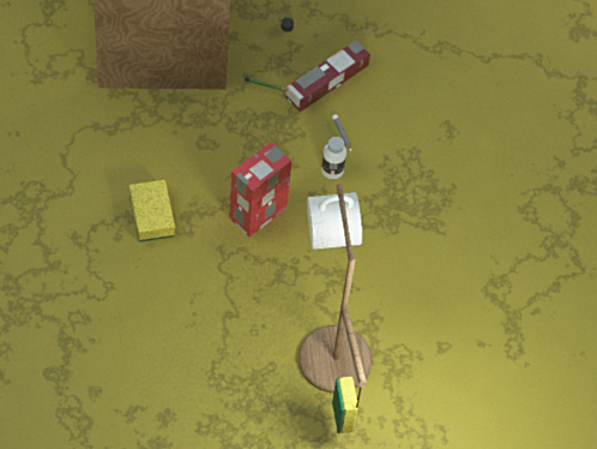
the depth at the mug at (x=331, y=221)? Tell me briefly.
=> Somewhere near 3.35 metres.
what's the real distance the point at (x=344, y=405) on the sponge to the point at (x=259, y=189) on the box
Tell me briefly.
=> ~0.46 metres
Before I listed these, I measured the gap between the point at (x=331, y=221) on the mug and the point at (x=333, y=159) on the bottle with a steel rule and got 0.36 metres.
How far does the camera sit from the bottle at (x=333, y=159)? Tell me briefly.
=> 3.71 metres from the camera.
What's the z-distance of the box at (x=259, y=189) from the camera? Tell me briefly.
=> That's 3.56 metres.
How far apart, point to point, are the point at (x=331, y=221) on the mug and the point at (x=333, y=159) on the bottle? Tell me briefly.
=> It comes to 0.36 metres.
